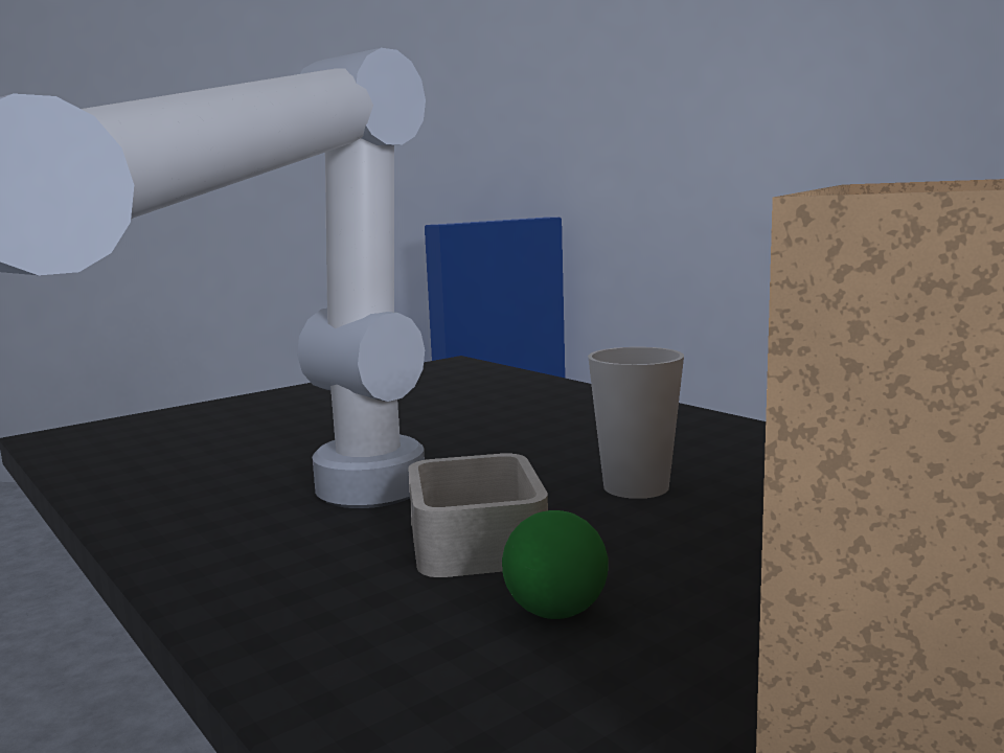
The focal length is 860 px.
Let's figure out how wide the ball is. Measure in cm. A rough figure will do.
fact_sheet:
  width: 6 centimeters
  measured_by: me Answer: 6 centimeters
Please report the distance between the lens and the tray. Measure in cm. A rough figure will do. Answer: 56 centimeters
